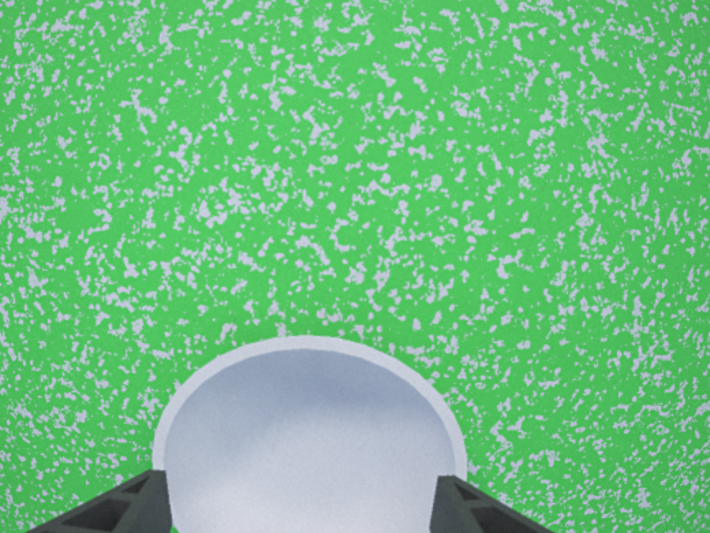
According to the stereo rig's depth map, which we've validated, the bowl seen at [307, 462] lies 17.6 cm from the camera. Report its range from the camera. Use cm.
17.6 cm
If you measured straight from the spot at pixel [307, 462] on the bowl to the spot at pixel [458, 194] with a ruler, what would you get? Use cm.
10.3 cm
